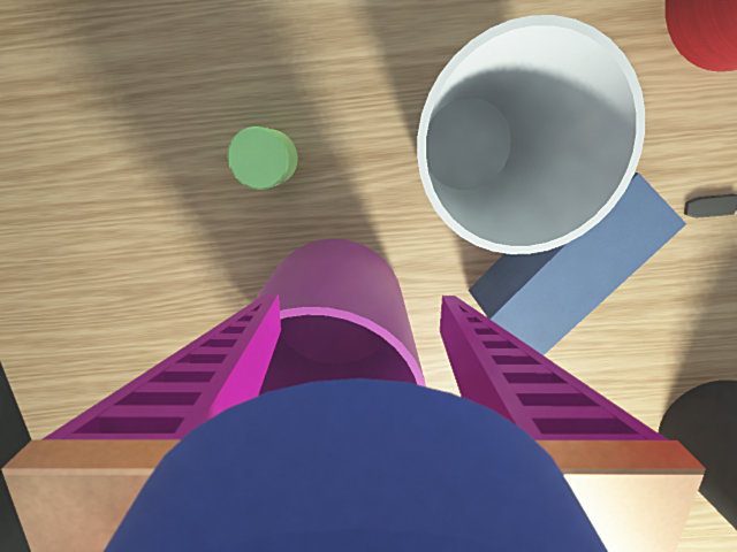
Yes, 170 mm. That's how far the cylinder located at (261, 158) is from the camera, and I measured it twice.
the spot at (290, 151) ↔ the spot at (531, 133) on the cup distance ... 101 mm
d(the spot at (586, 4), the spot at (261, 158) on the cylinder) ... 153 mm
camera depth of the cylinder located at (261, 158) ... 170 mm
